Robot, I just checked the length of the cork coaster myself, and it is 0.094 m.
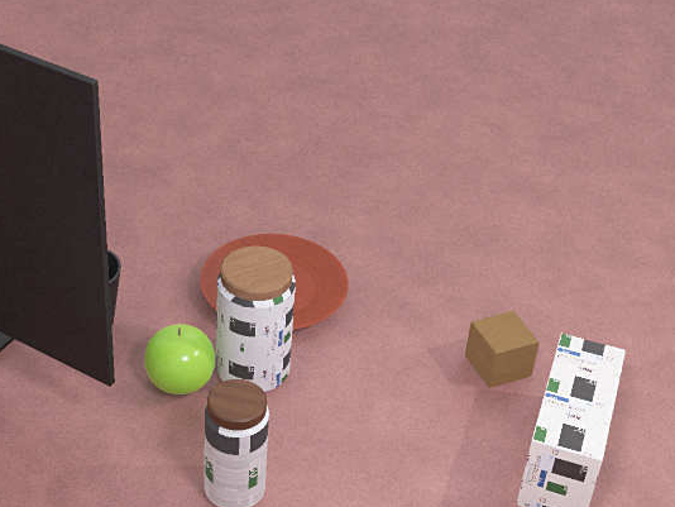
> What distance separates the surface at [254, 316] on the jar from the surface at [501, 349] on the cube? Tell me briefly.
Estimated: 0.28 m.
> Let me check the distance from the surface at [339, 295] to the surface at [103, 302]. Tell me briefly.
Estimated: 0.38 m.
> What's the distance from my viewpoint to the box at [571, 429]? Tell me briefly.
Somewhere near 1.25 m.
